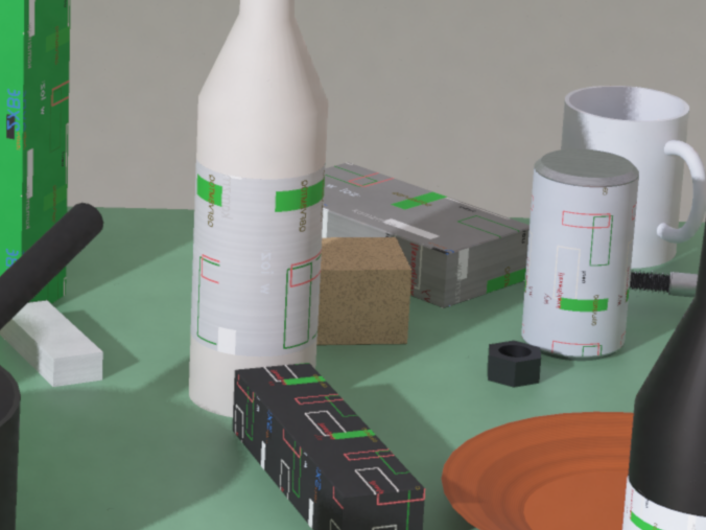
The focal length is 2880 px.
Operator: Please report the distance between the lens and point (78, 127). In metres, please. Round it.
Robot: 4.2
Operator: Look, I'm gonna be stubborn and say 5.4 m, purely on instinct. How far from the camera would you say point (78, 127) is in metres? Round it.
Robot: 4.2
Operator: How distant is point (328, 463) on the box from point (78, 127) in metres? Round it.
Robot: 2.7
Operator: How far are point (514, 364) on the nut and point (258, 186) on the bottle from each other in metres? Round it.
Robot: 0.2
